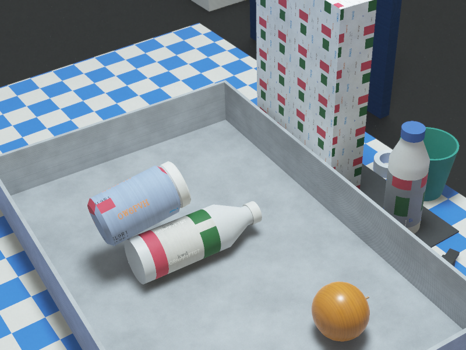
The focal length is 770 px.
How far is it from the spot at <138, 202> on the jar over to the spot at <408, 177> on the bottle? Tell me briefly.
Approximately 34.5cm.
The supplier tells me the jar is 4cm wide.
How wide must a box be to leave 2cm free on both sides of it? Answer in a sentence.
Going by the figure you gave, it's 8cm.
